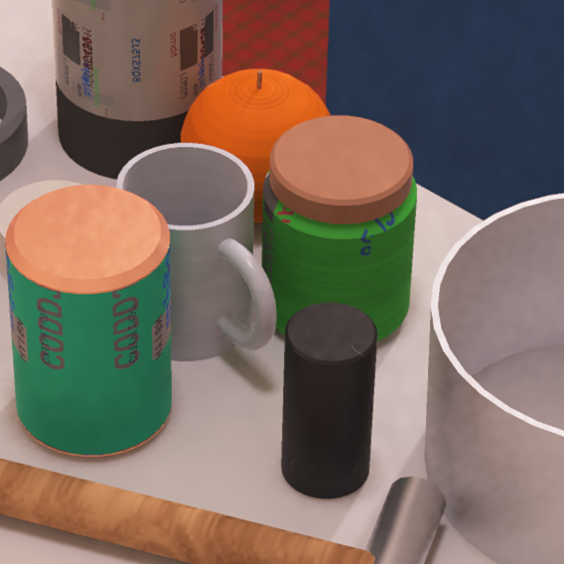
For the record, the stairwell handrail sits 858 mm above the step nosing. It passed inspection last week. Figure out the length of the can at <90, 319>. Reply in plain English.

That's around 126 mm.

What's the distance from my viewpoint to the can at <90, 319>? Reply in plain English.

It's 1147 mm away.

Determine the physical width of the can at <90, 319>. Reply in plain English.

I'd put it at 73 mm.

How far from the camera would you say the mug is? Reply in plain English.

The mug sits about 1214 mm away.

